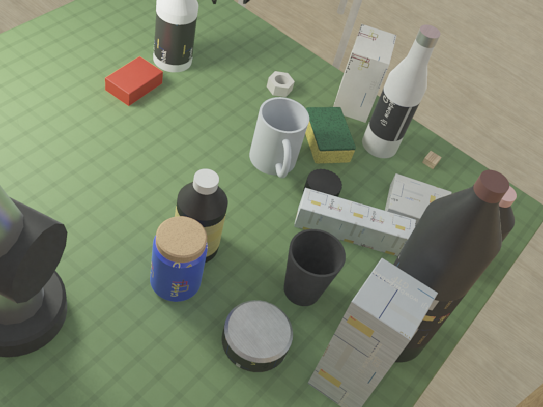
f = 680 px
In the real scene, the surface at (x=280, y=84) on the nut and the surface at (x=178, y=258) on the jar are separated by 48.1 cm, point to point.
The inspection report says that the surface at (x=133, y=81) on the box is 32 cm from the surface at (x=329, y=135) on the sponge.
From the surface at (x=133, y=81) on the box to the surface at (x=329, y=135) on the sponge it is 32 cm.
